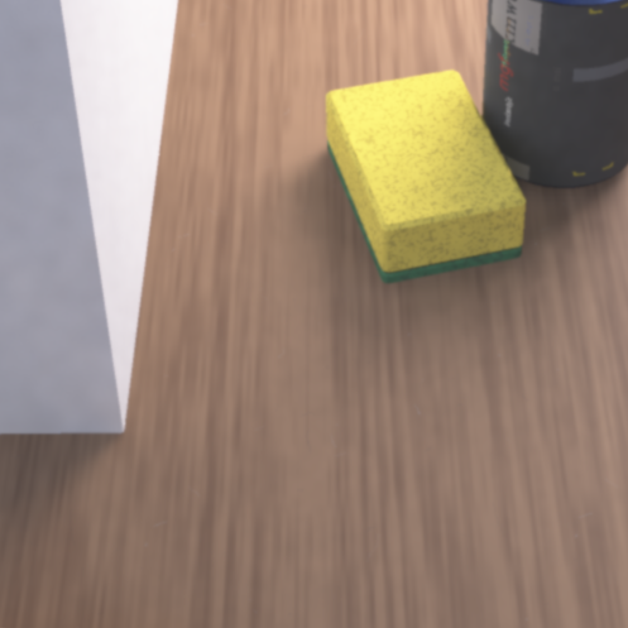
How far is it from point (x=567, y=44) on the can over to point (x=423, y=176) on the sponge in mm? 84 millimetres
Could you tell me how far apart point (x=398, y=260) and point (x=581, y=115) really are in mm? 106 millimetres
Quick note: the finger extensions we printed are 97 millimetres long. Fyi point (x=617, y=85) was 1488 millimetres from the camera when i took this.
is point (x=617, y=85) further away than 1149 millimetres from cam Yes
